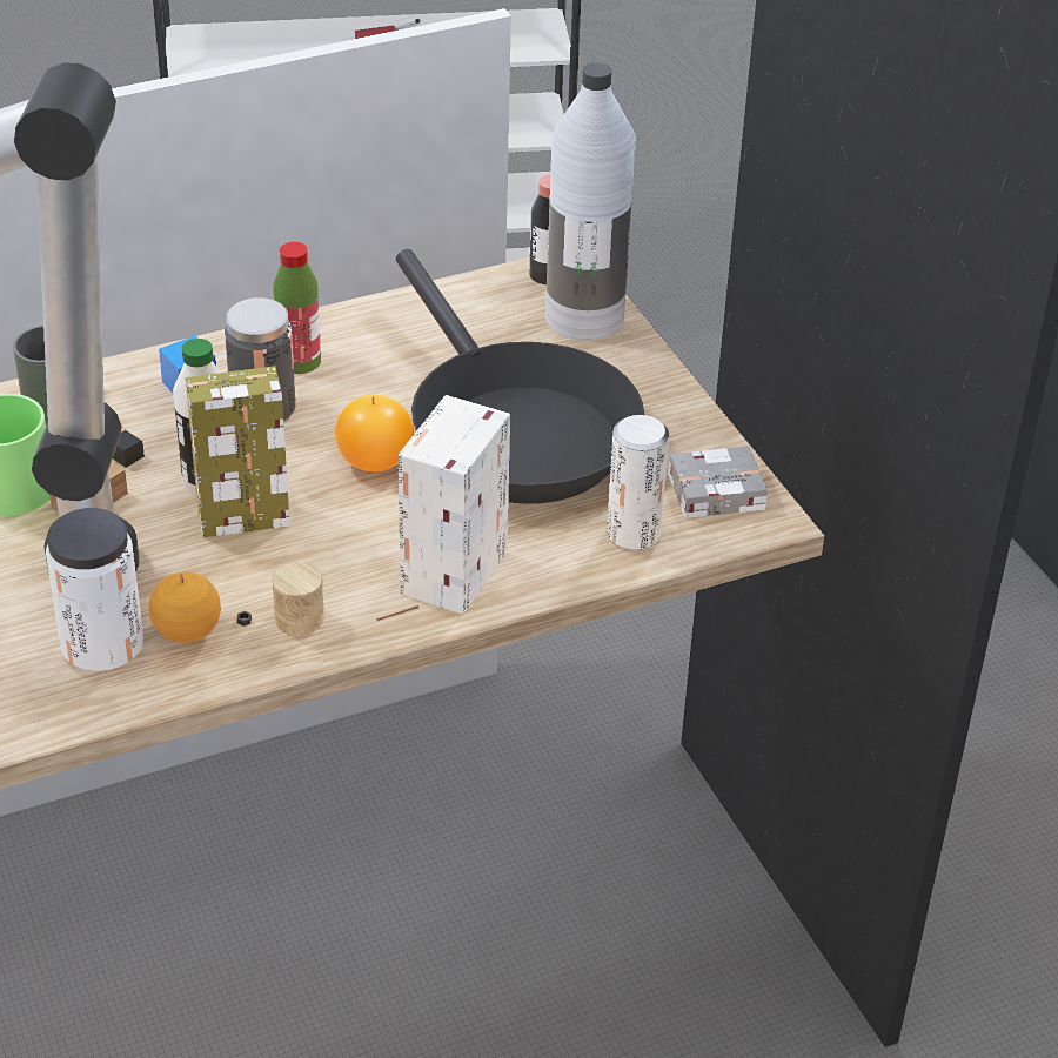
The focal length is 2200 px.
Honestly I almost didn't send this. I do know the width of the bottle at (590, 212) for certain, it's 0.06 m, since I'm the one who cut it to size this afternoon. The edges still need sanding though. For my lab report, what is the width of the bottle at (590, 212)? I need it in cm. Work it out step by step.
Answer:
True size: about 6.0 cm (from the question)
Answer: 6.0 cm
